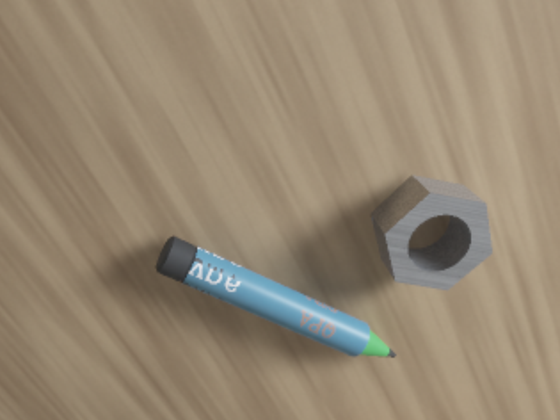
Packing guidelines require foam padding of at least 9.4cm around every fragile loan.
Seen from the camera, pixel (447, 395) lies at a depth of 23.2cm.
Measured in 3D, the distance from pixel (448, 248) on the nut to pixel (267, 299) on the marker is 6.4cm.
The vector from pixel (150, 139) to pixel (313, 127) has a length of 5.3cm.
